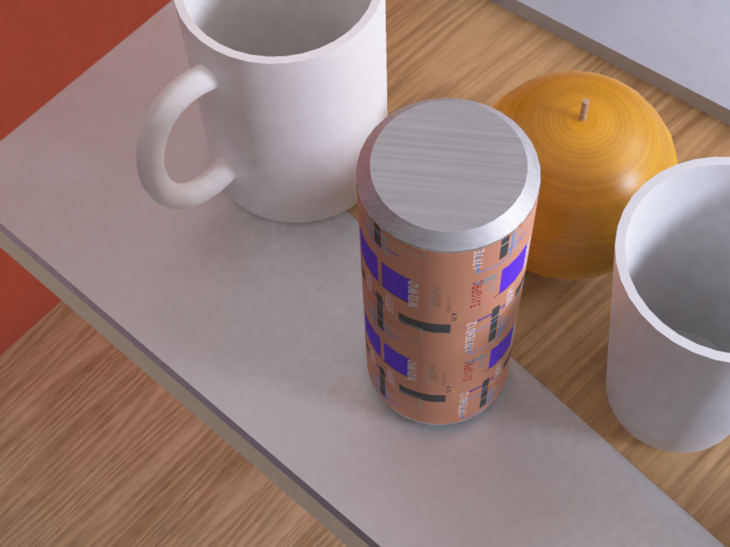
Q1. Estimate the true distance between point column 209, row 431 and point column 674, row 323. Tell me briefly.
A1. Close to 33in.

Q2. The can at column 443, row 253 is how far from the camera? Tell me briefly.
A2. Around 14in.

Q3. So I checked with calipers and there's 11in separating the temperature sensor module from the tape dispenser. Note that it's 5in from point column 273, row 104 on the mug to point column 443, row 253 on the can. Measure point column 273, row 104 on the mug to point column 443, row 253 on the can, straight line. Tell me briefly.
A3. Straight line: 5in.

